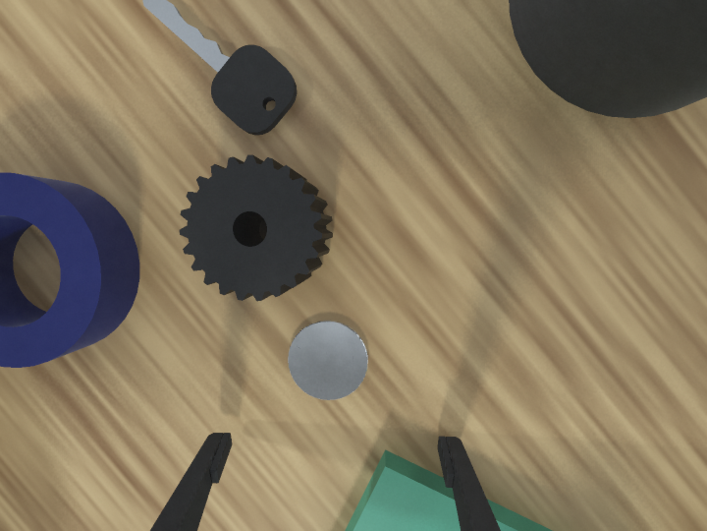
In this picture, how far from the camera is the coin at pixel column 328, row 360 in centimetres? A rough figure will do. 13 cm
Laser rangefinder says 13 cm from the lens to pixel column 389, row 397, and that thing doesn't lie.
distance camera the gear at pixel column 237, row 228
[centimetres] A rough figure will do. 11 cm
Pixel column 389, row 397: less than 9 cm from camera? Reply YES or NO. NO
